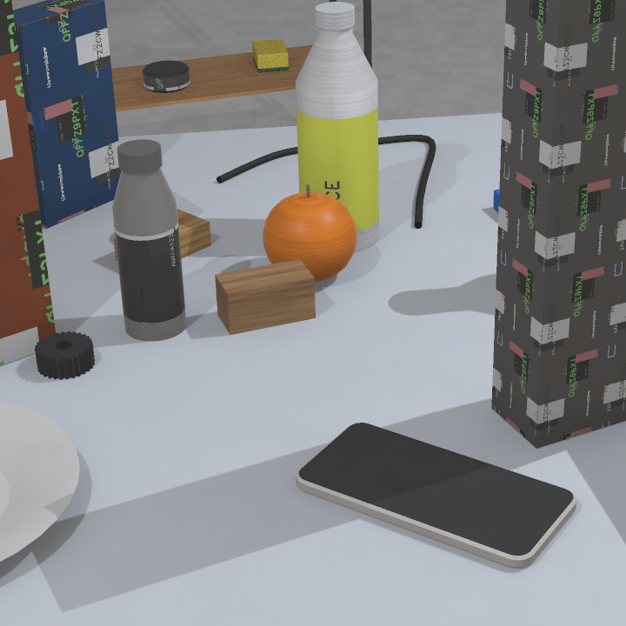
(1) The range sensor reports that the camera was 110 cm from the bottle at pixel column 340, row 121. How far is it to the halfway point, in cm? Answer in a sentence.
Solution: It works out to 55 centimetres.
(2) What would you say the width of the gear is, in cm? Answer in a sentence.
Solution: The true width of the gear is 3.9 centimetres.
